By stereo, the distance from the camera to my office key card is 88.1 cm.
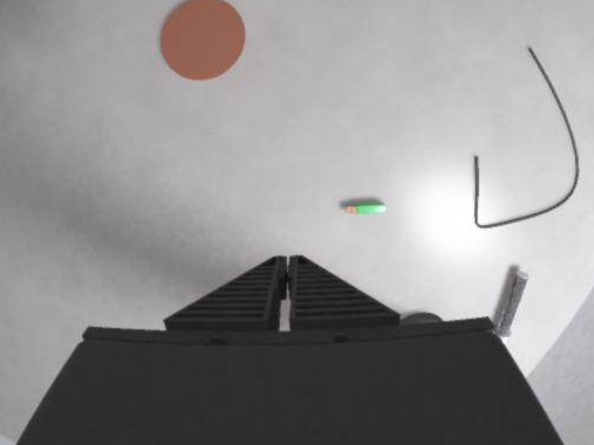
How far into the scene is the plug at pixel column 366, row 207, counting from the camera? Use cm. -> About 39.2 cm
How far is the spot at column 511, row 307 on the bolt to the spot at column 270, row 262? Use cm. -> About 43.3 cm
